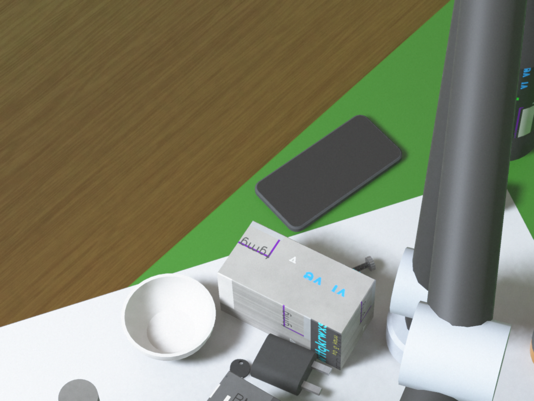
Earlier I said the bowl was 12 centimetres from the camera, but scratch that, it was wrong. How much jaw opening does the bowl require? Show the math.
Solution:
Distance from the camera: about 142.9 cm
Edges: (136, 348), (201, 284)
Size in the image = sqrt((201 - 136)^2 + (348 - 284)^2) = 91 px
Focal length: about 1570 px
True size = distance from the camera * size in the image / focal length = 142.9 * 91 / 1570 = 8.3 cm
